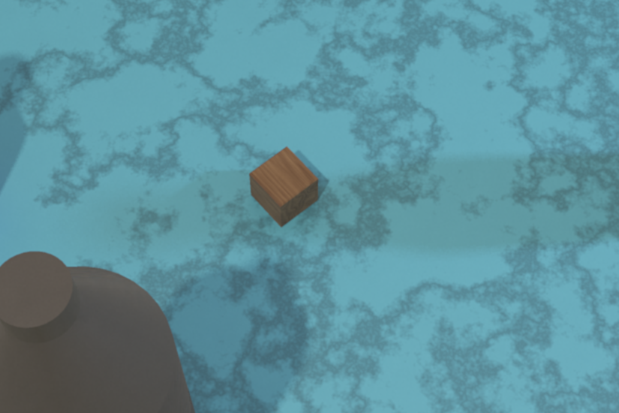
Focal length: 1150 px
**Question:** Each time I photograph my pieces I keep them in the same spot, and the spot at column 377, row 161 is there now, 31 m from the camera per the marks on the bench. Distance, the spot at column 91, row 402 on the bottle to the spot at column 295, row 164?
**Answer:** I get 13.1 inches.

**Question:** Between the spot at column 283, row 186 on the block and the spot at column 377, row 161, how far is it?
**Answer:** Just about 3.2 inches.

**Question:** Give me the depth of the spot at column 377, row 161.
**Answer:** 31 m can't be right. It looks like about 31.4 inches.

